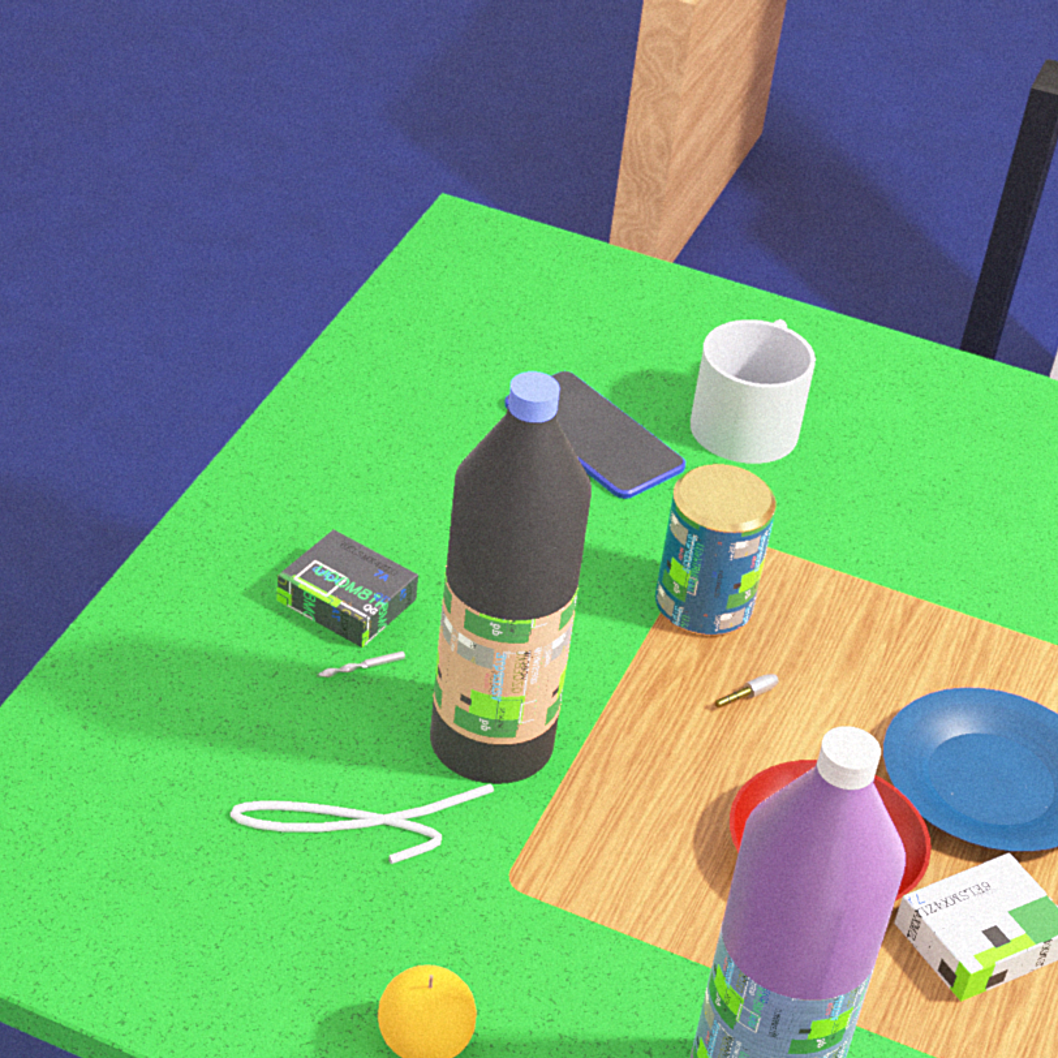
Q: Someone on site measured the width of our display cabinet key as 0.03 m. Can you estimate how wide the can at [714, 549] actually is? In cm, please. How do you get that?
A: Distance from the camera ≈ 168.3 cm
Edges: (665, 540), (764, 560)
Size in the image = √((764 - 665)² + (560 - 540)²) = 101 px
Focal length ≈ 2320 px
Real size = distance from the camera × size in the image / focal length = 168.3 × 101 / 2320 = 7.3 cm
